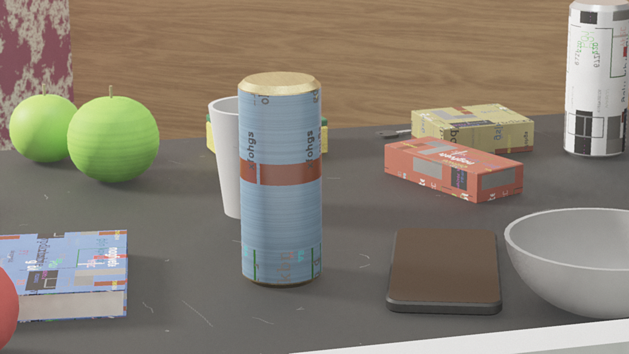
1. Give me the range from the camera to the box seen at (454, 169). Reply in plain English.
The camera is separated from the box seen at (454, 169) by 109.1 centimetres.
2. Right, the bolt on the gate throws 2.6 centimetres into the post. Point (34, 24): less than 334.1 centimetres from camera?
Nope
